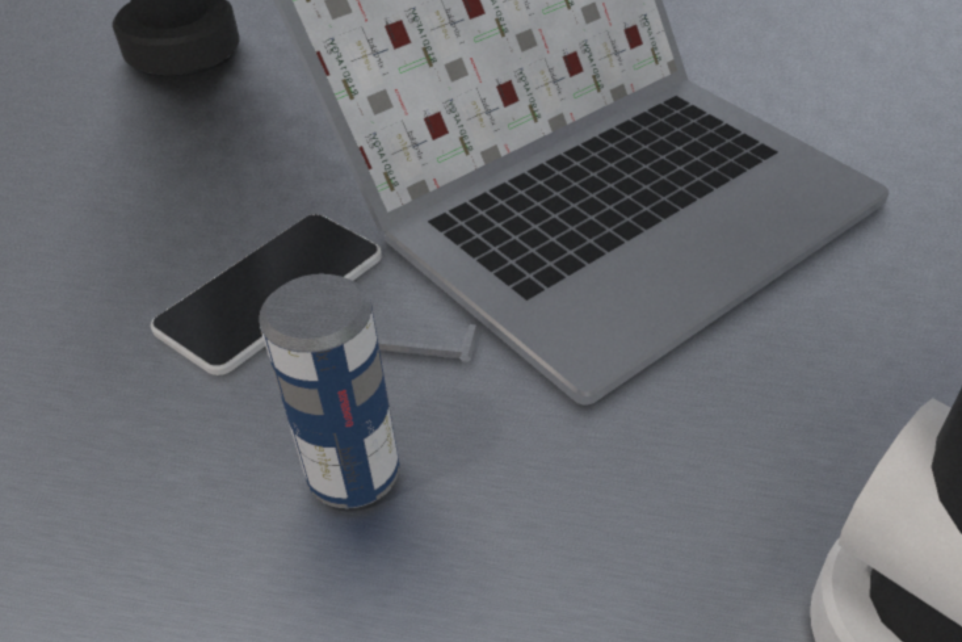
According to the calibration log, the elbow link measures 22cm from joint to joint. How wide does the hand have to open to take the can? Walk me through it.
Distance ≈ 47.1 cm
Endpoints: (283, 401), (383, 381)
Apparent span = √((383 − 283)² + (401 − 381)²) = 102 px
Focal length ≈ 940 px
Real span = distance × apparent span ÷ focal length = 47.1 × 102 ÷ 940 = 5.1 cm
